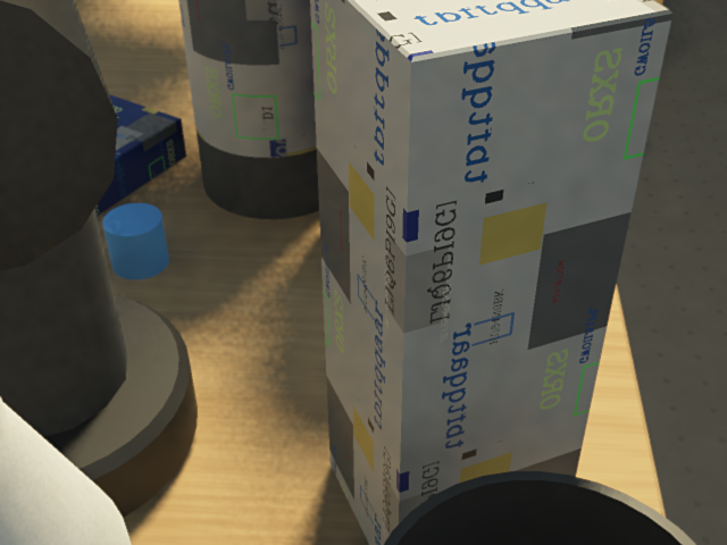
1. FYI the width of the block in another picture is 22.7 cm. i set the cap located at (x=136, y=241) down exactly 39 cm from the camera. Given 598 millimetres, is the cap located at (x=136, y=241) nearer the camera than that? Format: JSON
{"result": true}
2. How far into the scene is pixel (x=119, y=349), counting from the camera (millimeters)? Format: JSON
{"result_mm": 306}
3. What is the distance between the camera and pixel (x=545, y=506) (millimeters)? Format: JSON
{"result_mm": 214}
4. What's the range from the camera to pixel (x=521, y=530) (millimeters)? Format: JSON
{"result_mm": 220}
